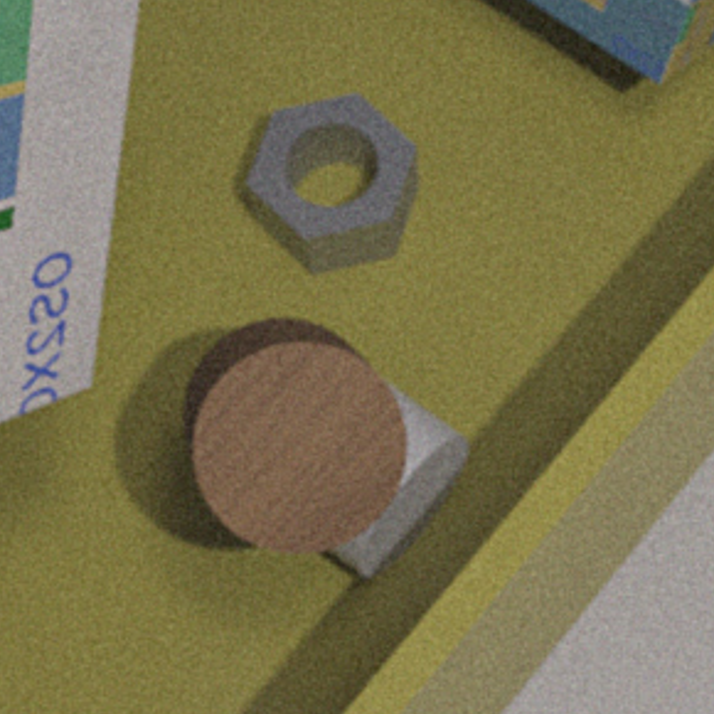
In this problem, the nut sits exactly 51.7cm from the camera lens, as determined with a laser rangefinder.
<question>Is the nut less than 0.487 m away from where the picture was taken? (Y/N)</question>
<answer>N</answer>
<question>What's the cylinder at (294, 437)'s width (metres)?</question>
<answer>0.048 m</answer>
